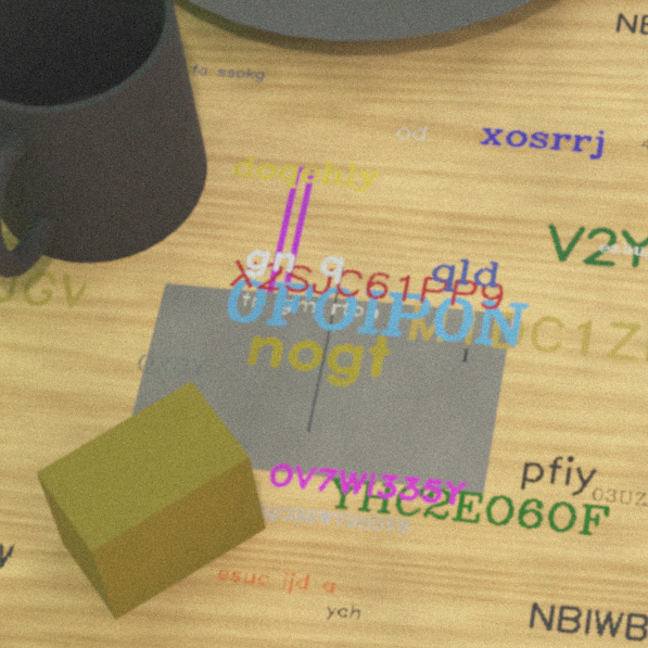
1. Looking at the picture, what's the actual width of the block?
71 mm
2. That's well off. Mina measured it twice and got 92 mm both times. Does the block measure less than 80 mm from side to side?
no
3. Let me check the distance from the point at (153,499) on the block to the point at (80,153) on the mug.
183 mm
